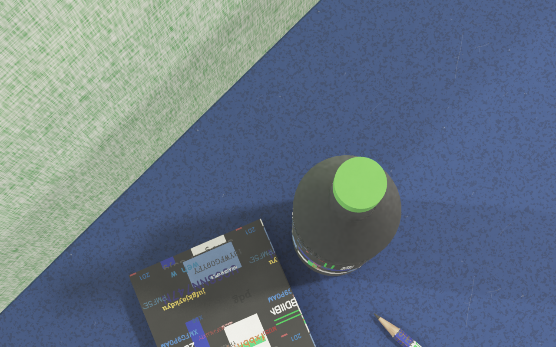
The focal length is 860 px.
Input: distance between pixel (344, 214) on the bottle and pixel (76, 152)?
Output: around 24.9 inches
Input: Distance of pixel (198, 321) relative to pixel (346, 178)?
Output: around 12.2 inches
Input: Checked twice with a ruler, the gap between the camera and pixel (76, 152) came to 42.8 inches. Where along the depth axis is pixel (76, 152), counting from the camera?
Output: 42.8 inches
